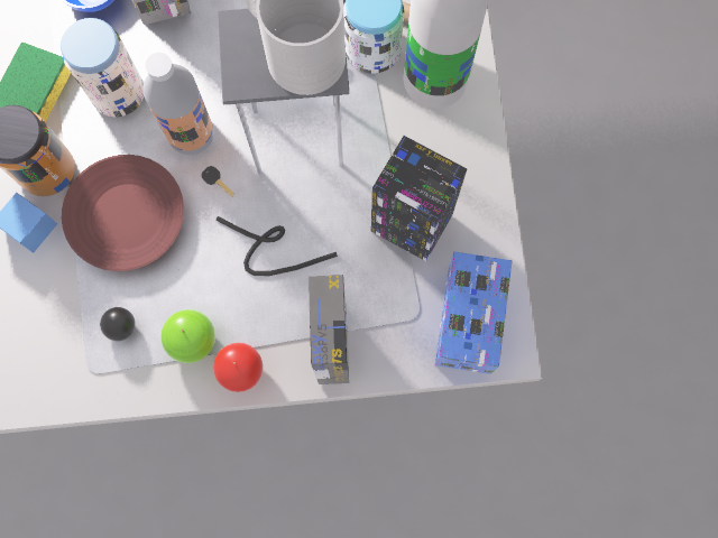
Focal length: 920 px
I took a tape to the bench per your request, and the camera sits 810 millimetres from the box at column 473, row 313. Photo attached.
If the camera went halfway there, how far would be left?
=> 405 millimetres
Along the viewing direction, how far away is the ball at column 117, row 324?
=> 831 millimetres
